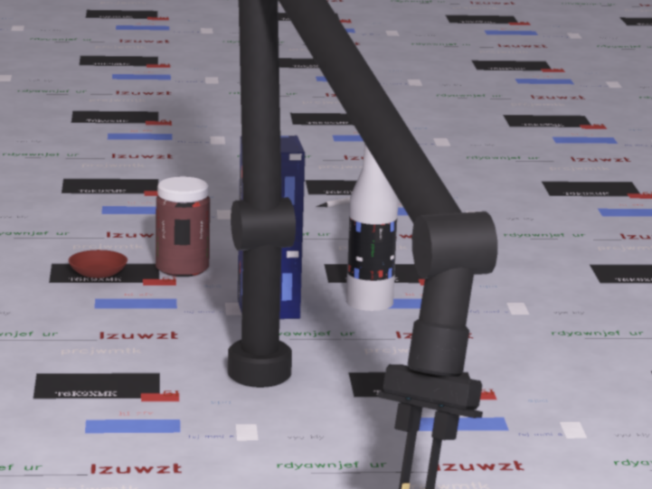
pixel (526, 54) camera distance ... 3.74 m.
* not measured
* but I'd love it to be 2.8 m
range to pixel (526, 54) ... 3.74 m.
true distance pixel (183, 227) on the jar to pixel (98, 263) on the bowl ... 0.13 m.
